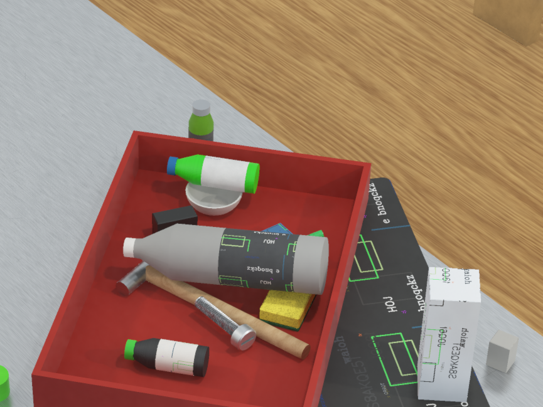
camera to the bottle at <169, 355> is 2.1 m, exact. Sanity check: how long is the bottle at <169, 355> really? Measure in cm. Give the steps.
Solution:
Depth ≈ 210.0 cm, as given
Endpoints: (125, 348), (208, 362)
Size in the image = √((208 - 125)² + (362 - 348)²) = 84 px
Focal length ≈ 1830 px
True size = depth × size in the image / focal length = 210.0 × 84 / 1830 = 9.6 cm
